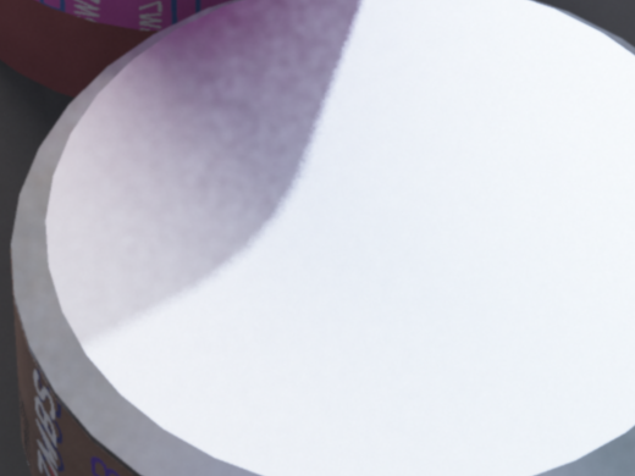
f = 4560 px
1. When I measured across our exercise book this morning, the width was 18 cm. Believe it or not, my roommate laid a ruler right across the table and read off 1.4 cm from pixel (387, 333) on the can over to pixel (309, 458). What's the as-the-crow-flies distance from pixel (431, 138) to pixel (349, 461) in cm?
about 3.4 cm
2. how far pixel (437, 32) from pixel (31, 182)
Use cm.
about 3.7 cm
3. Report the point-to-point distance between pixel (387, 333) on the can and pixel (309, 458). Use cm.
1.4 cm
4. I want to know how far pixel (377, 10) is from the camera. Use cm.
about 38.3 cm
